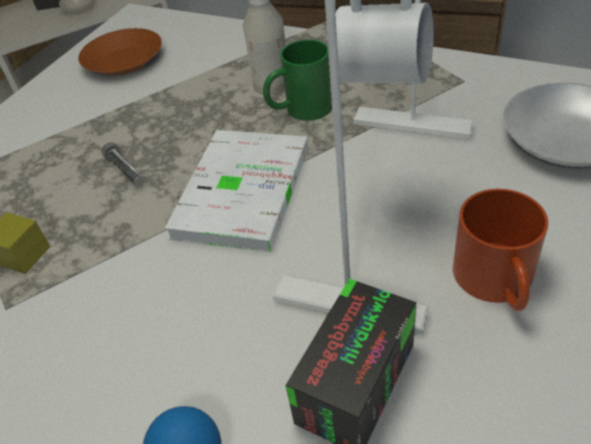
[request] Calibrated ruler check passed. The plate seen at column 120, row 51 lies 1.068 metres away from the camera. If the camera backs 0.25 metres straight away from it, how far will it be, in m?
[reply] 1.318
